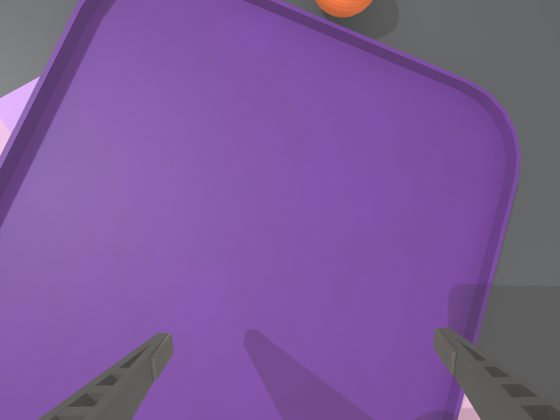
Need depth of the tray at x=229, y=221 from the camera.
0.181 meters.
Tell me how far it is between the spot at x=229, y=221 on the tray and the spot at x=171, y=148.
0.049 meters.
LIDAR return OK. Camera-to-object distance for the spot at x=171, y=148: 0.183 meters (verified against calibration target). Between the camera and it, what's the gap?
0.183 meters.
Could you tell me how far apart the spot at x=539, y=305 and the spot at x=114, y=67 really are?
0.275 meters.
